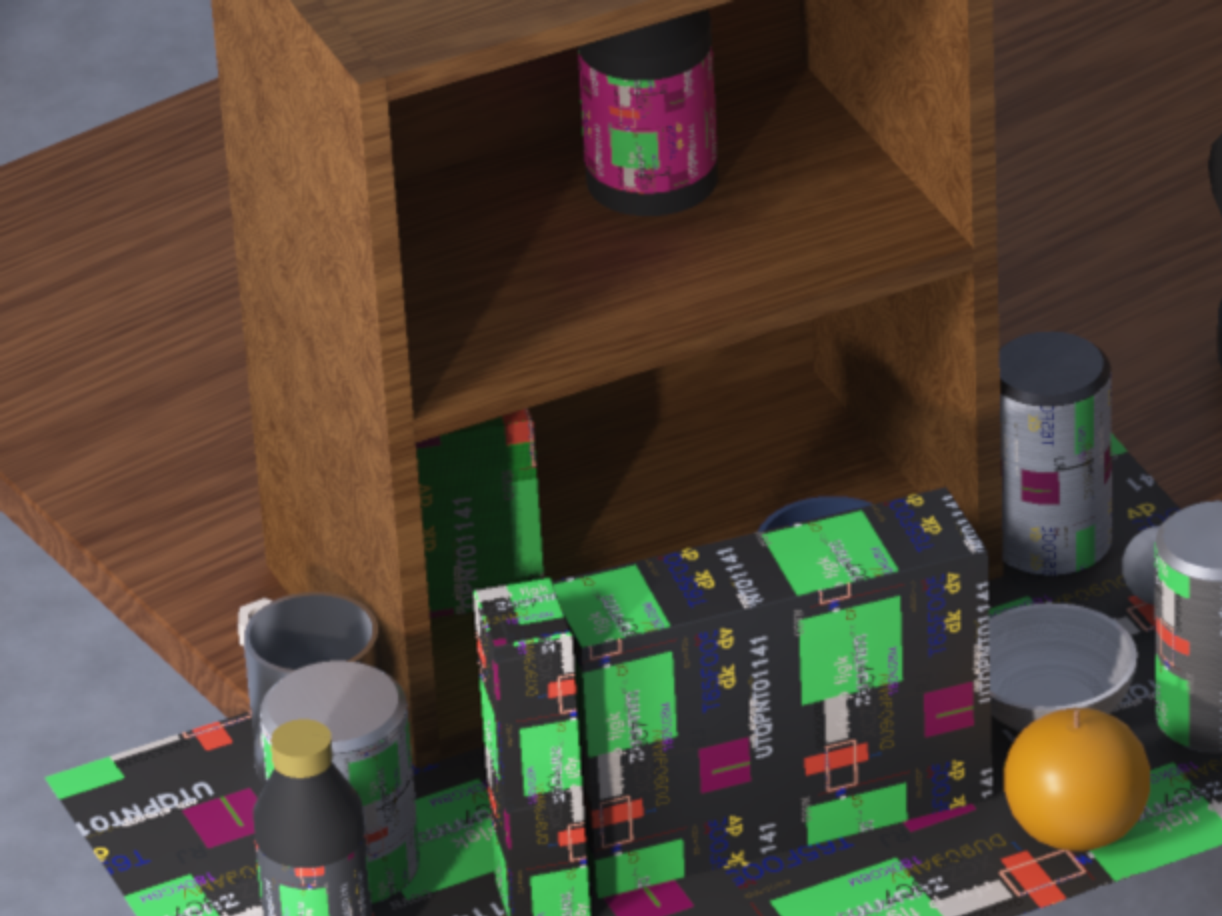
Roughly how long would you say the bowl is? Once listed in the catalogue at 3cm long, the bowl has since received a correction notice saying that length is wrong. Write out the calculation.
Depth ≈ 375.1 cm
Edges: (991, 668), (1135, 665)
Size in the image = √((1135 - 991)² + (668 - 665)²) = 144 px
Focal length ≈ 7100 px
Real size = depth · size in the image / focal length = 375.1 · 144 / 7100 = 7.6 cm
